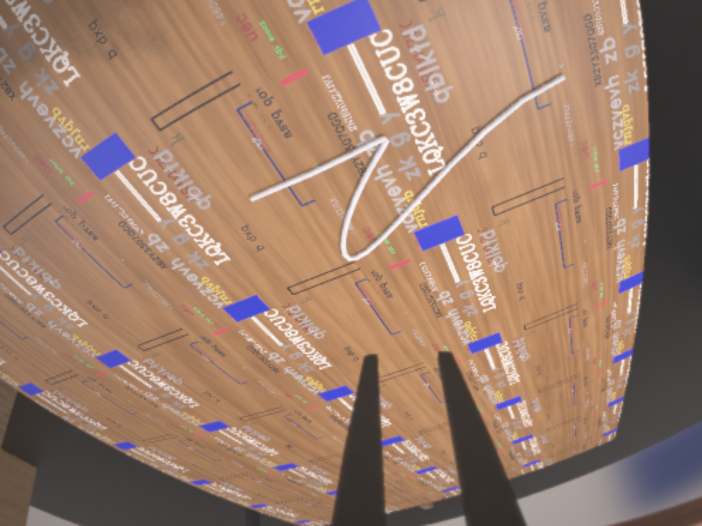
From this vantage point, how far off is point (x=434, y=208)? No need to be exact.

29 cm

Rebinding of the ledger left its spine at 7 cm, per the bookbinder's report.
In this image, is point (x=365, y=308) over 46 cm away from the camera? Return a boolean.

false

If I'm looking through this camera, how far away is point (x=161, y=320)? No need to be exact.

35 cm

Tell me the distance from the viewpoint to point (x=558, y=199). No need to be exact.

30 cm

